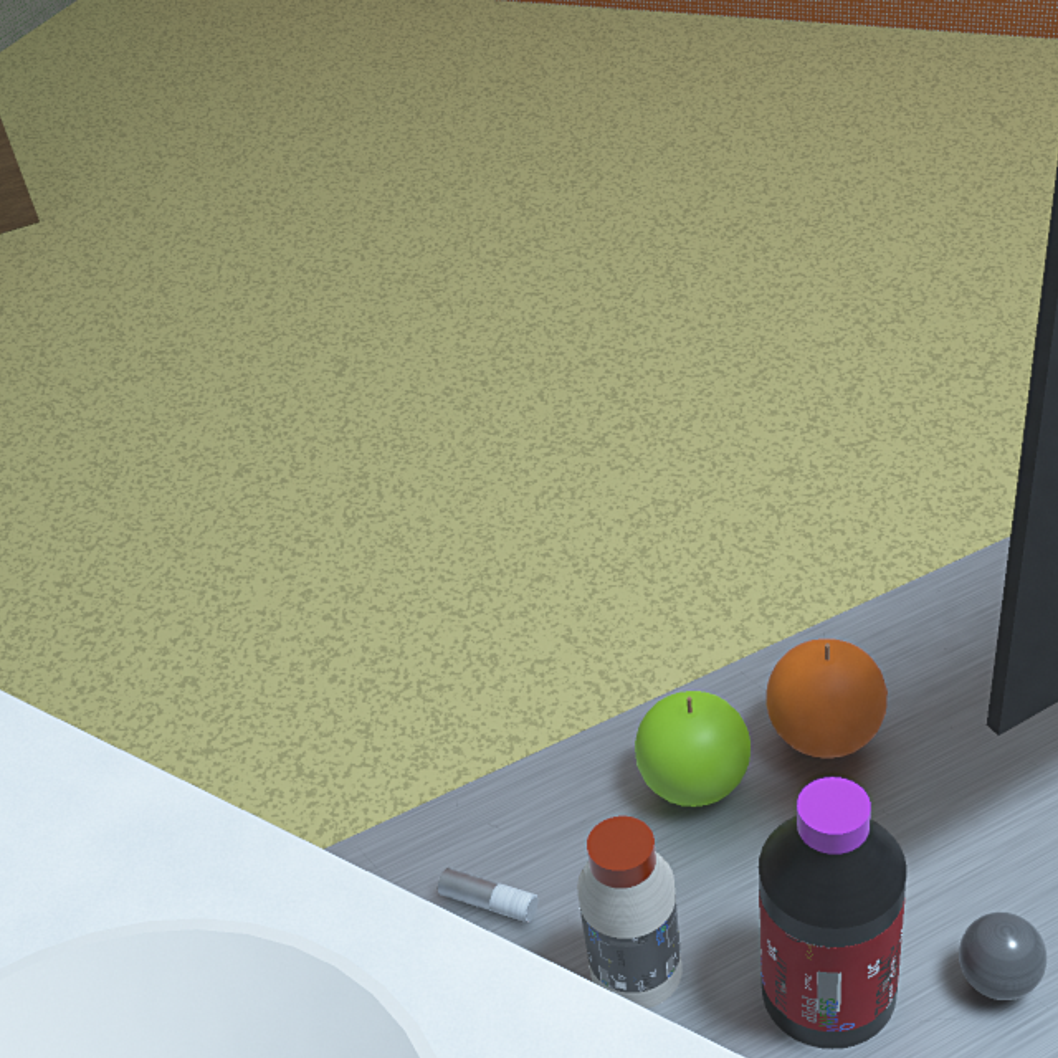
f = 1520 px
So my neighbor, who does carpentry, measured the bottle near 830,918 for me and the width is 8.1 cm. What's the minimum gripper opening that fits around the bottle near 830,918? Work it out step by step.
Physical size ≈ 8.1 cm (as stated)
So the width is 8.1 cm.
